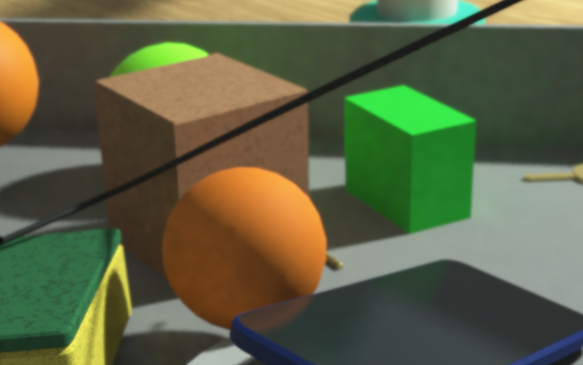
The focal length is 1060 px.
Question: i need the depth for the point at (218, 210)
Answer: 394 mm

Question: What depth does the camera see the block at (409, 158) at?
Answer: 516 mm

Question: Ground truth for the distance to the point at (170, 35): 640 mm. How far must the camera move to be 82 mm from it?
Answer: 558 mm

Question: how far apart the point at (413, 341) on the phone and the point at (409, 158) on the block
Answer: 162 mm

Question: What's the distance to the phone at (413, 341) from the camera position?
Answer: 368 mm

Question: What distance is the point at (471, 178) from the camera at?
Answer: 537 mm

